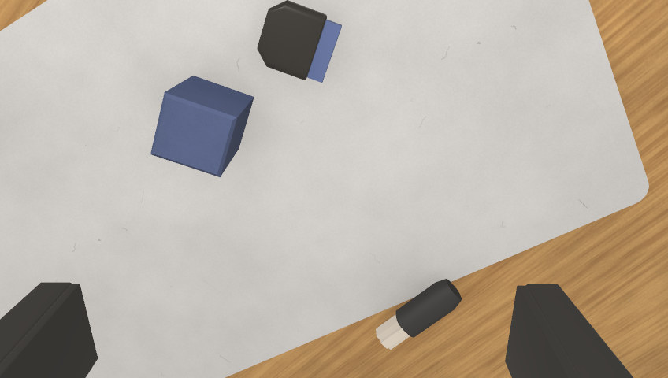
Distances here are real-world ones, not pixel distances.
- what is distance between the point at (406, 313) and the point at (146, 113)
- 16.2 centimetres.
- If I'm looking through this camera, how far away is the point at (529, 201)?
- 24.6 centimetres.
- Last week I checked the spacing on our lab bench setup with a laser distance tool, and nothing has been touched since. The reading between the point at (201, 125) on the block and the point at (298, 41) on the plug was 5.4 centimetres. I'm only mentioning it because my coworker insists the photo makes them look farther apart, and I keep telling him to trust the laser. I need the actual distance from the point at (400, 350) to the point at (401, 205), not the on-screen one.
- 9.1 centimetres.
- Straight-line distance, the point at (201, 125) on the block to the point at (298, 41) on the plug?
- 5.4 centimetres.
